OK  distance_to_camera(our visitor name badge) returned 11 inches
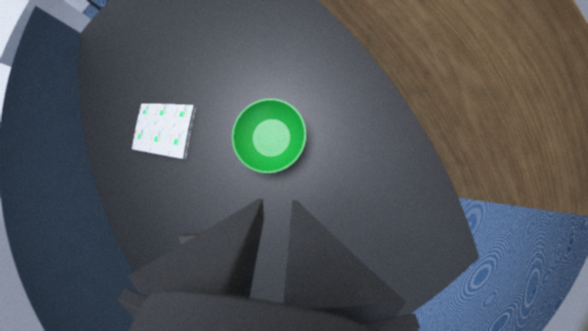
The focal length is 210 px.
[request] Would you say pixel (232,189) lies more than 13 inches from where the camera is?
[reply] yes
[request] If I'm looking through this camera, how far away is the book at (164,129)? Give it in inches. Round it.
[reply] 17
